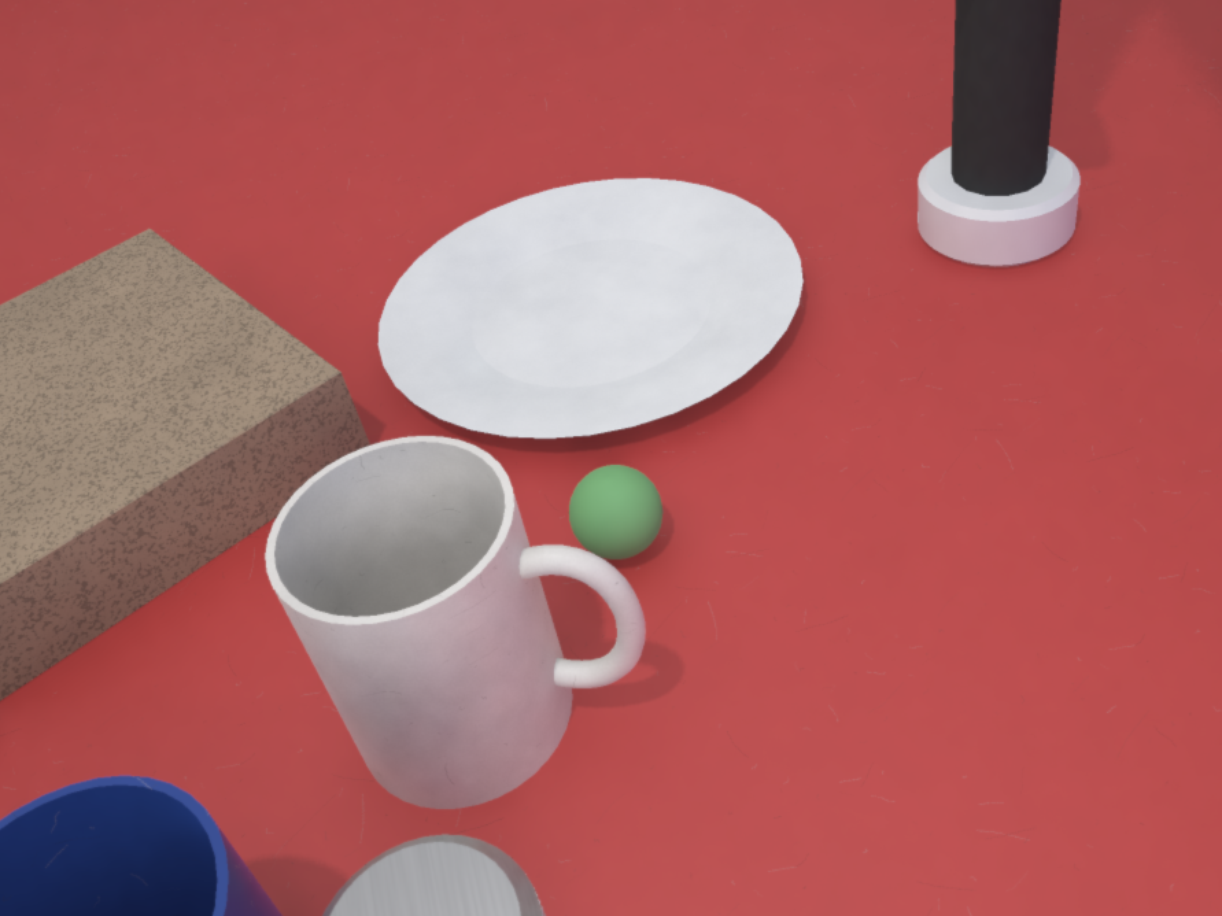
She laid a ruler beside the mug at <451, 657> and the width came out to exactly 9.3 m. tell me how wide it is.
About 9.3cm, going by the photo. Is 9.3 m a typo?
